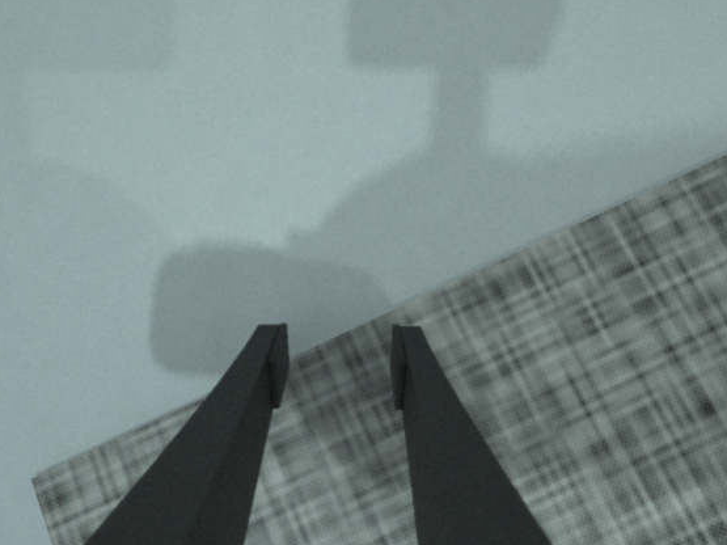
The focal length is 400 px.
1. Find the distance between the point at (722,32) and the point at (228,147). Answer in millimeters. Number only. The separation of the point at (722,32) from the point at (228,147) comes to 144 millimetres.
144
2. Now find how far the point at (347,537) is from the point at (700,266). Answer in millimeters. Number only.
114
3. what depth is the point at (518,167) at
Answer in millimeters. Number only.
113
